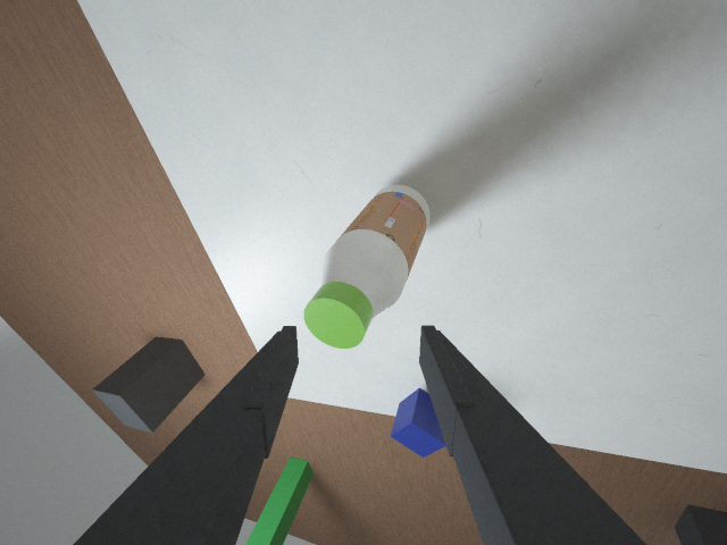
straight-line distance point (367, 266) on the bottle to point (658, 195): 17.7 cm
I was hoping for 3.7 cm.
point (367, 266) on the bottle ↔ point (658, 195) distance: 17.7 cm
